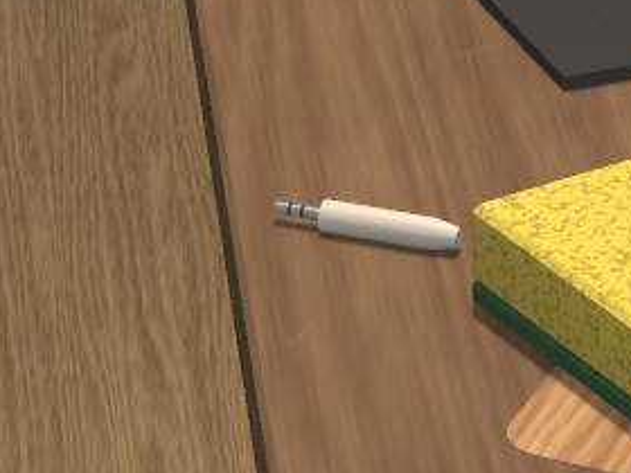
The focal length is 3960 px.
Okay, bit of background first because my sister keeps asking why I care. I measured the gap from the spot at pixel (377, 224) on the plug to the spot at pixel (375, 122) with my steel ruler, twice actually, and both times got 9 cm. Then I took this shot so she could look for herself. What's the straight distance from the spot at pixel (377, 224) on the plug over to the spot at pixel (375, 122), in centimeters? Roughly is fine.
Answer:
You said it's 9 cm.
